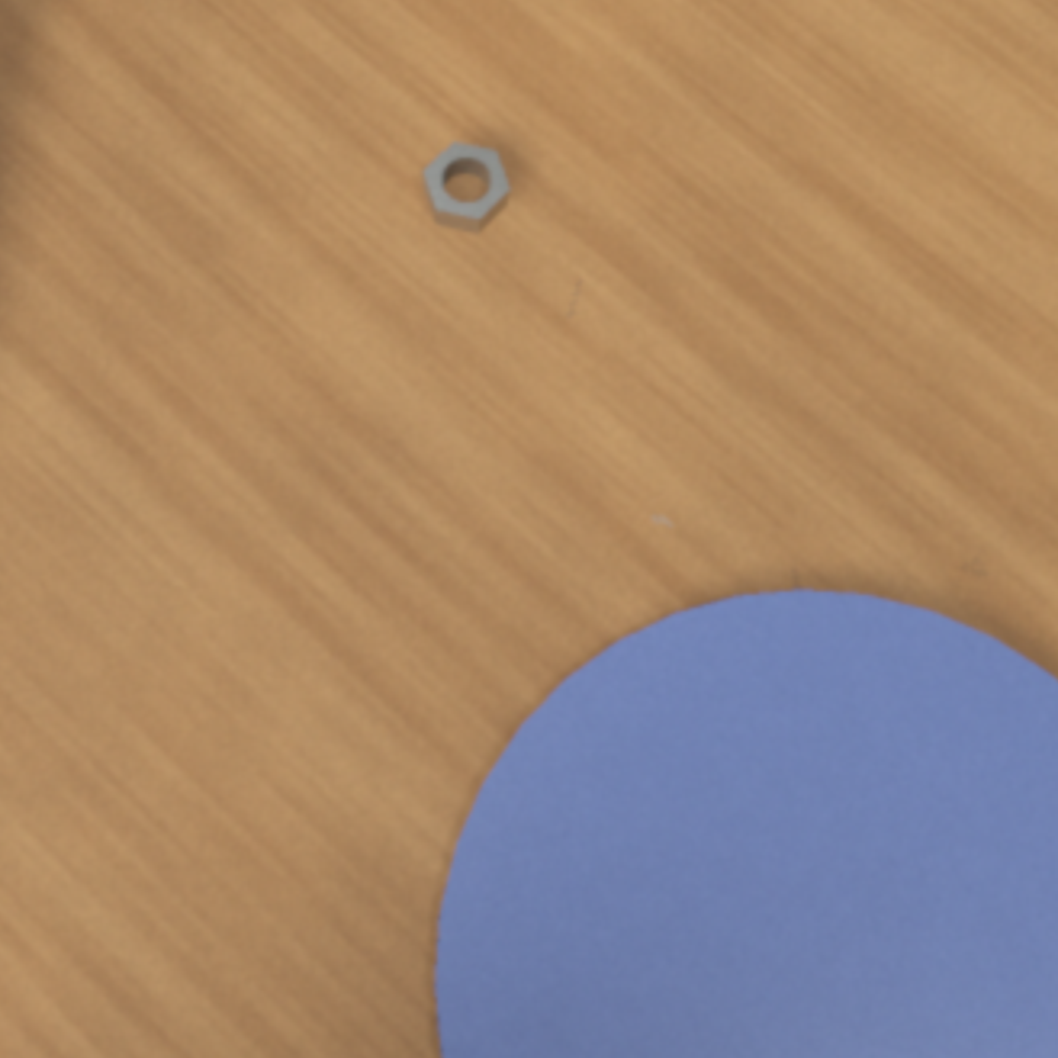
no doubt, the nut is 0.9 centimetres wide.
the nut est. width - 0.9 centimetres.
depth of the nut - 23.6 centimetres.
